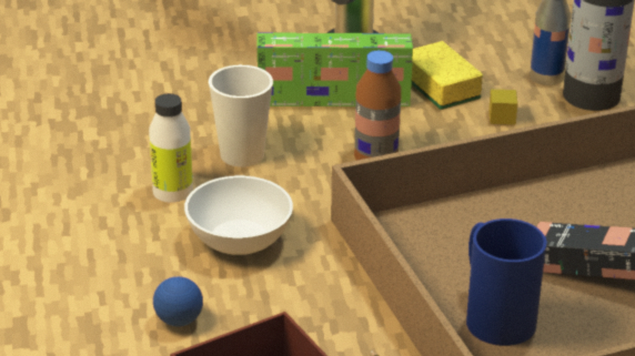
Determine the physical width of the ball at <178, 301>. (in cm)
about 5 cm
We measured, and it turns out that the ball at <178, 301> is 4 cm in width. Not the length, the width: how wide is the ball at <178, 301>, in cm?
4 cm
